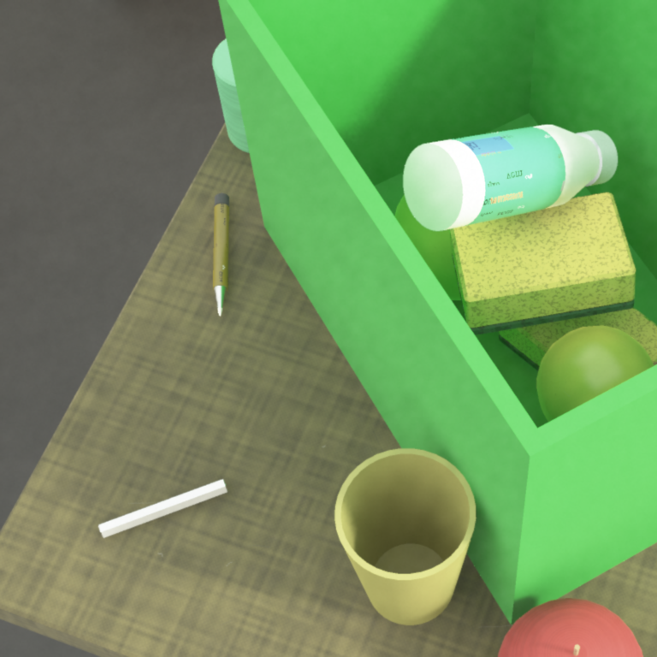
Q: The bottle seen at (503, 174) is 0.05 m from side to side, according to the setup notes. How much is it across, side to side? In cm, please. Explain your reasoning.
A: Actual size ~ 5.0 cm (given)
There's nothing to calculate: the width is 5.0 cm.
